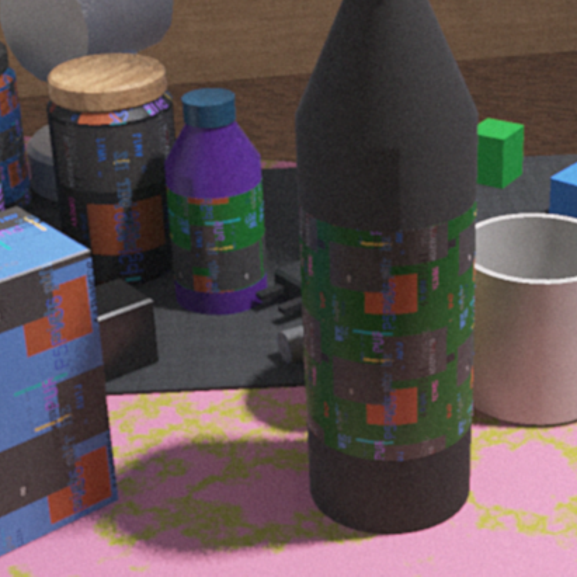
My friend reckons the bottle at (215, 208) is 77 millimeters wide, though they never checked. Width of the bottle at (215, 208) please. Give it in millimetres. 53
